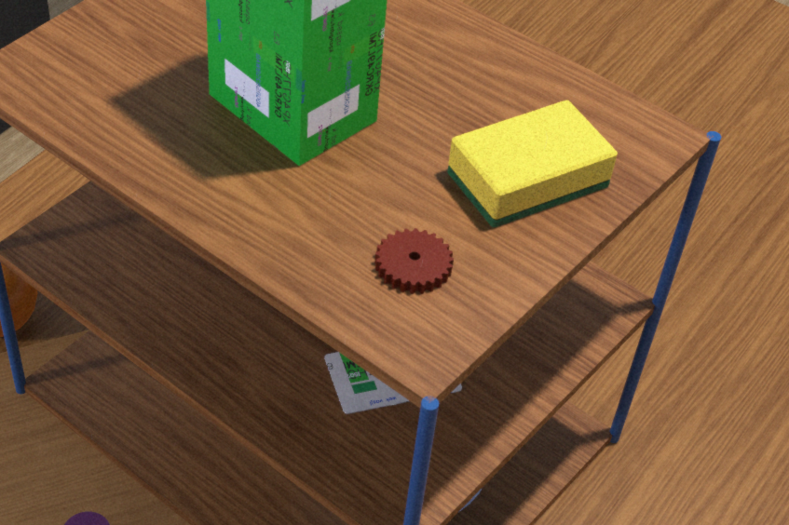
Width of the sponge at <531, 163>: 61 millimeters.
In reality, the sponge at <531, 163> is 61 millimeters wide.
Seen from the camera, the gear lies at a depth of 804 millimeters.
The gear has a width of 45 millimeters.
